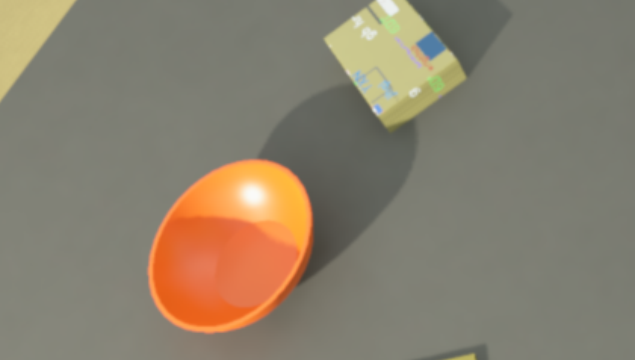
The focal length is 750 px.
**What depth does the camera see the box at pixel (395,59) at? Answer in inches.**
22.1 inches

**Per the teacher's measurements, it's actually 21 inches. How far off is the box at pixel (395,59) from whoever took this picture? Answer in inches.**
21 inches

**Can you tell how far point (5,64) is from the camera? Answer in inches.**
87.5 inches

